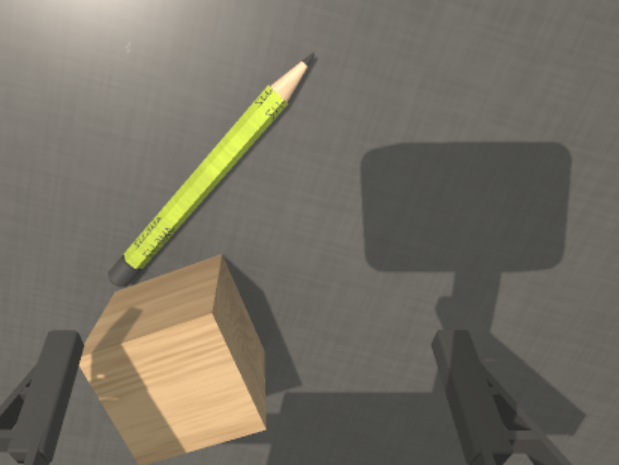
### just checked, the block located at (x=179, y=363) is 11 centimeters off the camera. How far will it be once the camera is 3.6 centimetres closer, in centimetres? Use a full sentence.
Going by the figure you gave, it's 7.4 centimetres.

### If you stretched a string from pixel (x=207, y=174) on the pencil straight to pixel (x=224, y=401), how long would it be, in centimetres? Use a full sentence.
As the crow flies, pixel (x=207, y=174) on the pencil to pixel (x=224, y=401) is 5.7 centimetres.

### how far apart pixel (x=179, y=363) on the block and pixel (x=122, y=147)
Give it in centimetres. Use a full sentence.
A straight line from pixel (x=179, y=363) on the block to pixel (x=122, y=147) would be 5.9 centimetres long.

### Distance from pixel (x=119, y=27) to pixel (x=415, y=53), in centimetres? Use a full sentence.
The distance from pixel (x=415, y=53) to pixel (x=119, y=27) is 7.3 centimetres.

